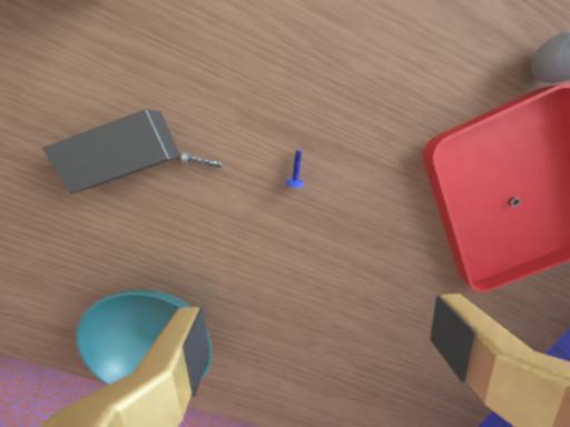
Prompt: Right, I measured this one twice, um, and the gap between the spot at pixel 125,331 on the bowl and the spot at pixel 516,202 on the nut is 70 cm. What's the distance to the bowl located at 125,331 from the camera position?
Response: 47 cm

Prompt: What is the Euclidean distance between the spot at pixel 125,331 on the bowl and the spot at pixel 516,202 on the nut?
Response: 70 cm

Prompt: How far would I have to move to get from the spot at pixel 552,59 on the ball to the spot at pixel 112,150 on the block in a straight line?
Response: 56.3 cm

